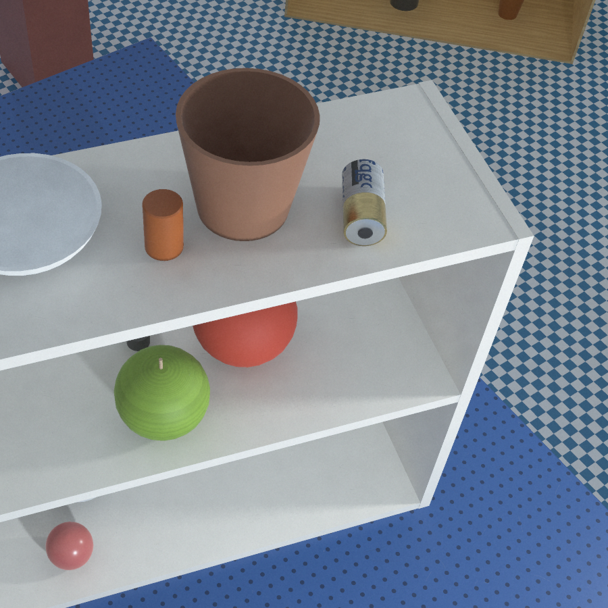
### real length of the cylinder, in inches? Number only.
1.7

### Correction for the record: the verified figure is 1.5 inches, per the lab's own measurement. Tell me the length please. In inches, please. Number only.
1.5

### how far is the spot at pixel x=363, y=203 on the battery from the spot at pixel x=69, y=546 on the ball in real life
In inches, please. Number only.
14

